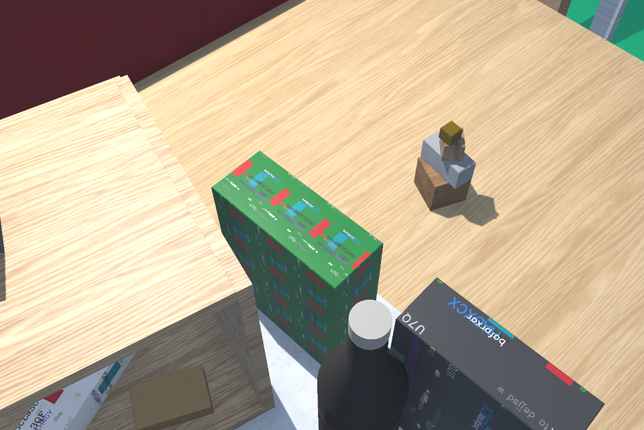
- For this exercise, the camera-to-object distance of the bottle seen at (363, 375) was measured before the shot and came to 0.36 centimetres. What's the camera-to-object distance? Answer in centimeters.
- About 49 centimetres, going by the photo. Is 0.36 centimetres a typo?
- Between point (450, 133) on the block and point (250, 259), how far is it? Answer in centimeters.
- I get 28 centimetres.
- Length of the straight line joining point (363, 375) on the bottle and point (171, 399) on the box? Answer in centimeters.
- roughly 28.4 centimetres
